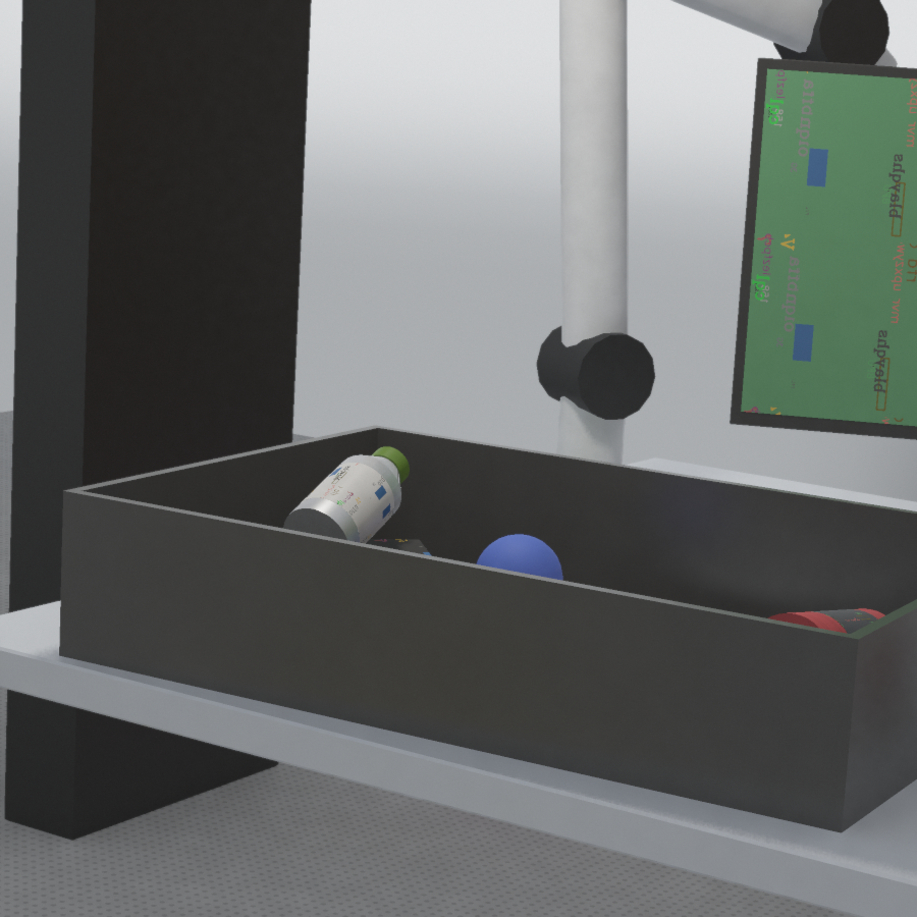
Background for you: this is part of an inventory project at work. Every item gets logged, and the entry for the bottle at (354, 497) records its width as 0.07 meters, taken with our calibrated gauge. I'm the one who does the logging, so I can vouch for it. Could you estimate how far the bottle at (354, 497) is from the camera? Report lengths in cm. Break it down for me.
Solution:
Real size = 7.0 cm (your figure)
Edges: (328, 476), (379, 527)
Size in pixels = sqrt((379 - 328)^2 + (527 - 476)^2) = 72 px
Focal length ≈ 2350 px
Depth = focal length * real size / size in pixels = 2350 * 7.0 / 72 = 228.5 cm
